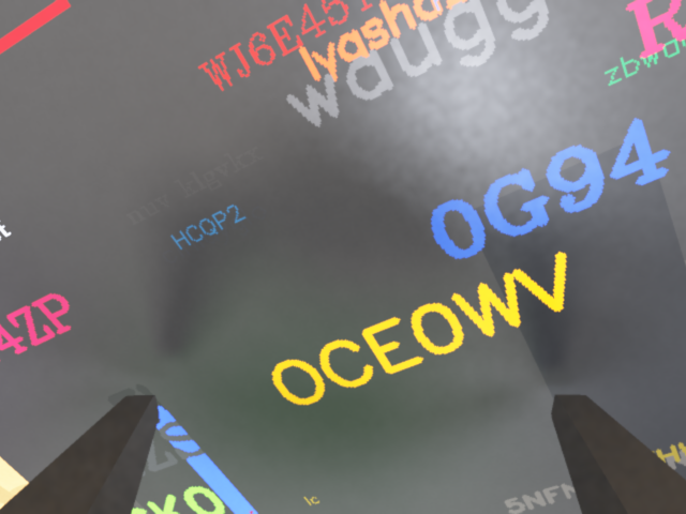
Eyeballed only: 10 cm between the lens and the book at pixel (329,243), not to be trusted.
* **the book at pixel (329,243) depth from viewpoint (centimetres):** 11
